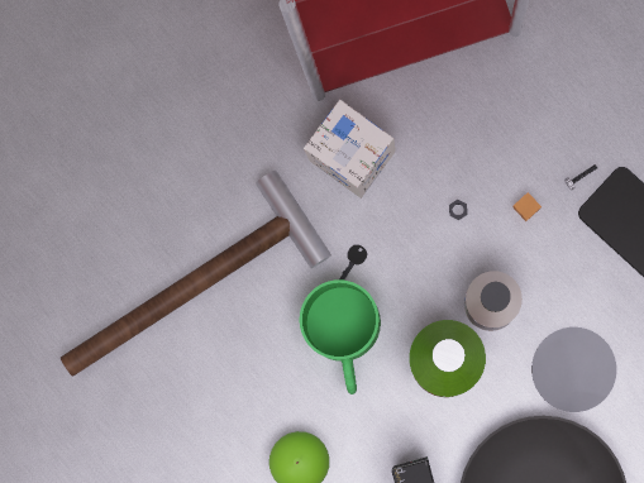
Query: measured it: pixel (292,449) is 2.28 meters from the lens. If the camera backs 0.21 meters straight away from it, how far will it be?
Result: 2.49 meters
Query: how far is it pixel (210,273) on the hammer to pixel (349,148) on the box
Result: 0.22 meters
